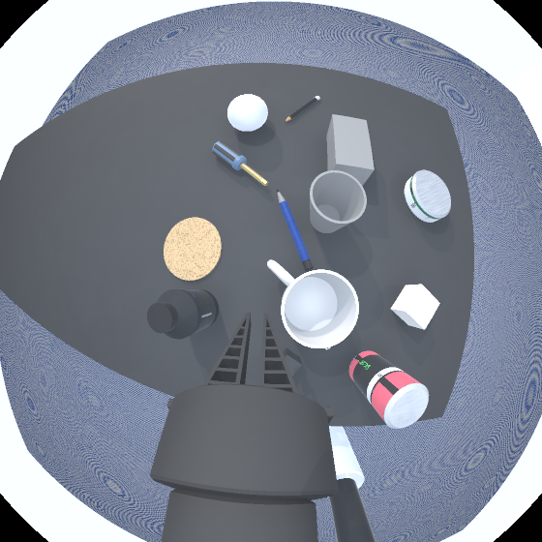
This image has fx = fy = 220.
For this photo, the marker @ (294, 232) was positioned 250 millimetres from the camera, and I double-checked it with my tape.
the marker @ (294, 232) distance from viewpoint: 250 millimetres.
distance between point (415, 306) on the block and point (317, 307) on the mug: 117 millimetres.
